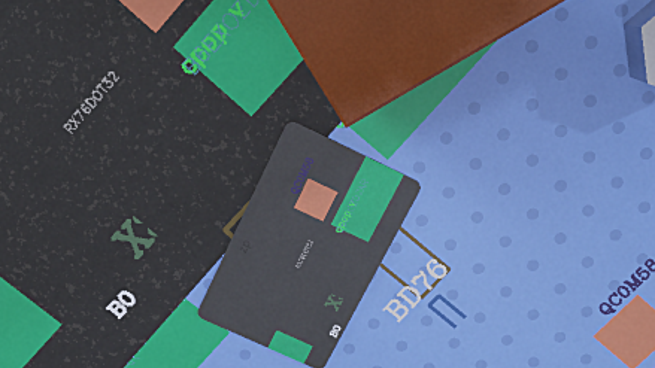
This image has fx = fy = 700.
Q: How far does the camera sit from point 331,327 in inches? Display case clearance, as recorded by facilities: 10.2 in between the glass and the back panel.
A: Around 10.6 in
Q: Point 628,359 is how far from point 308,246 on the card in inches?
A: Around 5.2 in
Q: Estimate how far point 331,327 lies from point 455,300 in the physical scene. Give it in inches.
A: Around 1.9 in
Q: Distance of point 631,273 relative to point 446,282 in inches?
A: Around 2.7 in
